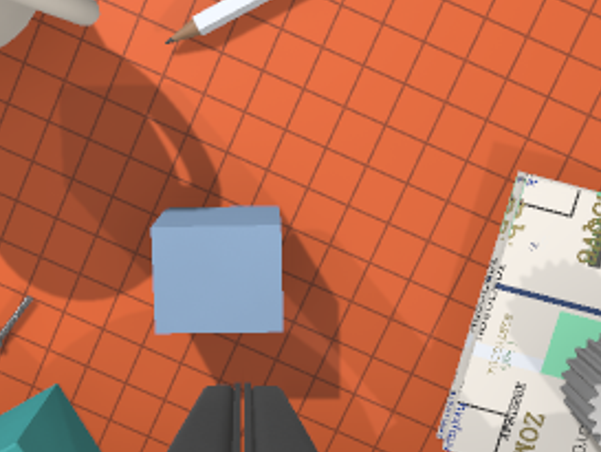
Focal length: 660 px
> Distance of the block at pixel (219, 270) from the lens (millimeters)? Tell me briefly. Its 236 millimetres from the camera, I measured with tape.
From what you told me, 236 millimetres.
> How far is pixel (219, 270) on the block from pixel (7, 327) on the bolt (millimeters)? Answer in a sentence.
It comes to 104 millimetres.
